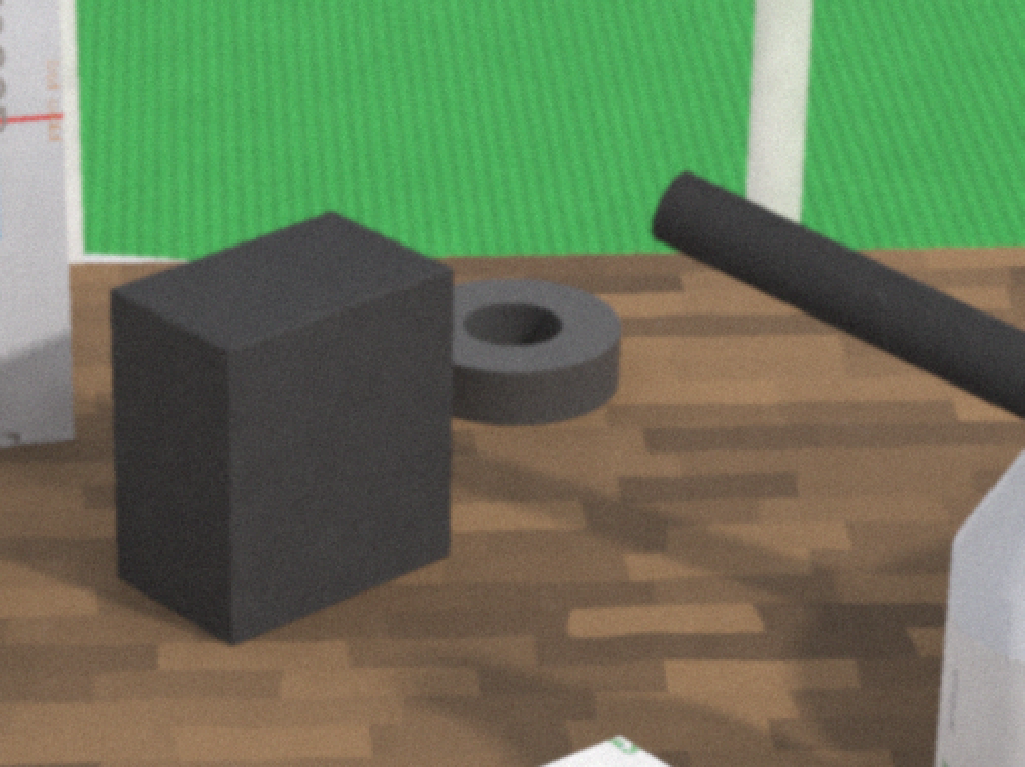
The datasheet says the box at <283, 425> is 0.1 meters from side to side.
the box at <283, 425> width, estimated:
0.1 meters
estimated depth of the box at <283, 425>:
1.25 meters
